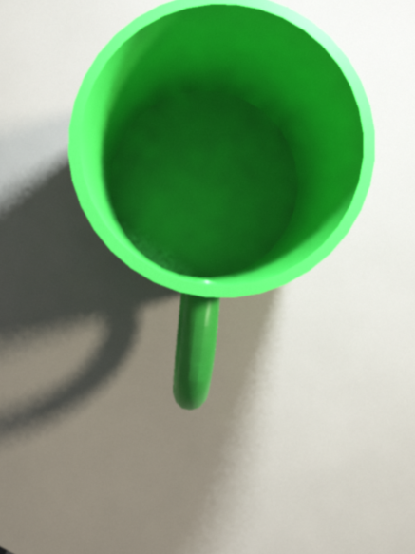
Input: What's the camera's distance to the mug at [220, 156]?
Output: roughly 31.7 centimeters
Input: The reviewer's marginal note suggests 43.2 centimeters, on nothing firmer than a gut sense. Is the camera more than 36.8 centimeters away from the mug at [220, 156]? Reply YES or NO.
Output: NO
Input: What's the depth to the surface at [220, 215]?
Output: roughly 31.7 centimeters
